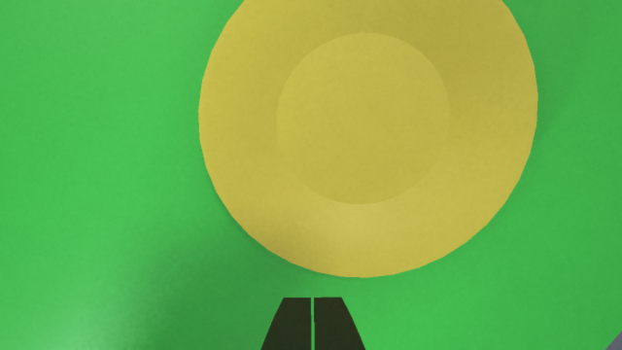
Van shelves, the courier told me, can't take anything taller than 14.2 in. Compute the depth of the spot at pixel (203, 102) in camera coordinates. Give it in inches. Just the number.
6.8
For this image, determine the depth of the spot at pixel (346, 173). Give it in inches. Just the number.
7.9
